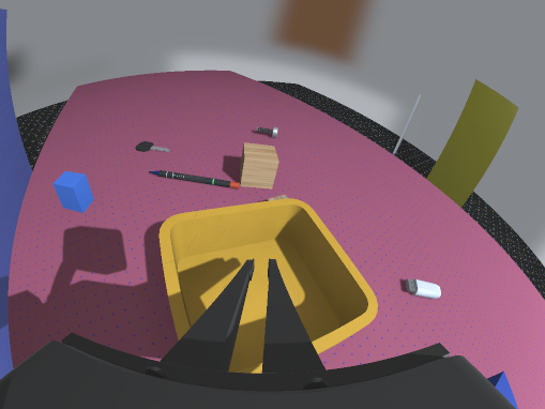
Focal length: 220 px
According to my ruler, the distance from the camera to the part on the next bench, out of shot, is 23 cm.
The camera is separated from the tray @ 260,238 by 19 cm.
